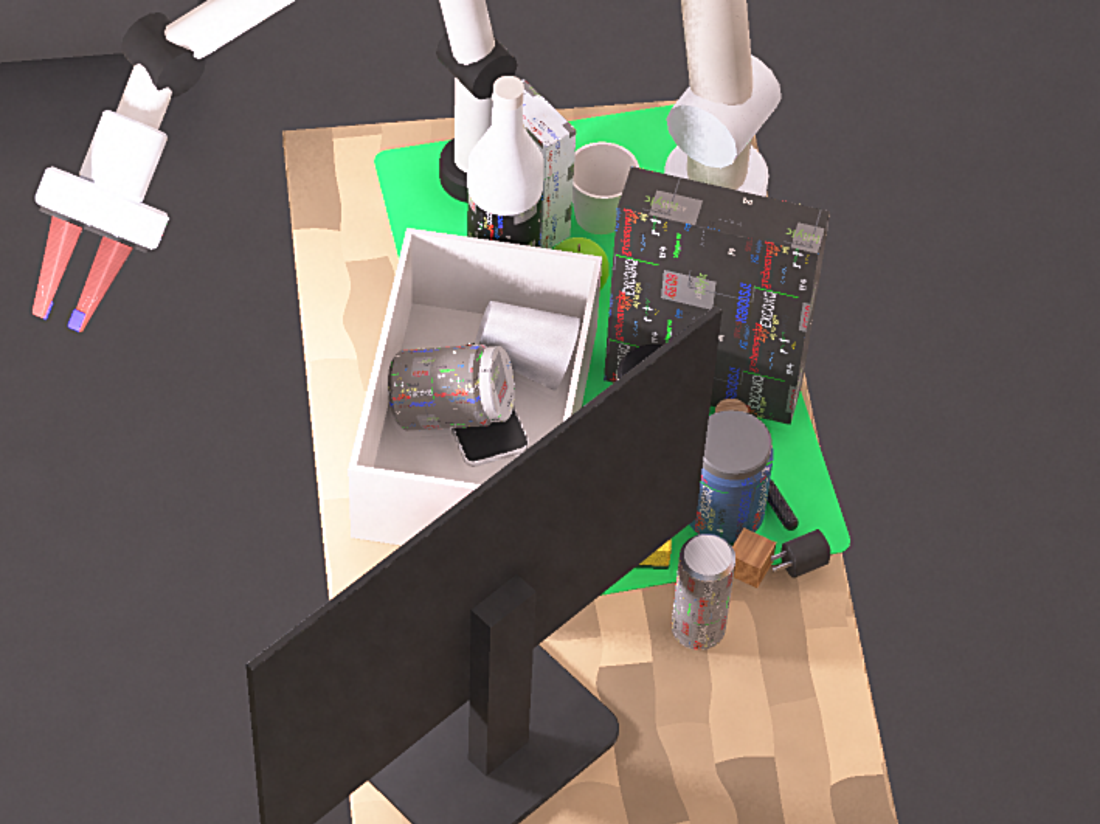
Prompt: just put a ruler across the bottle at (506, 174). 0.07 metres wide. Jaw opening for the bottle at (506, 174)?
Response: 0.07 metres.

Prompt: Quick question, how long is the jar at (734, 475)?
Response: 0.12 metres.

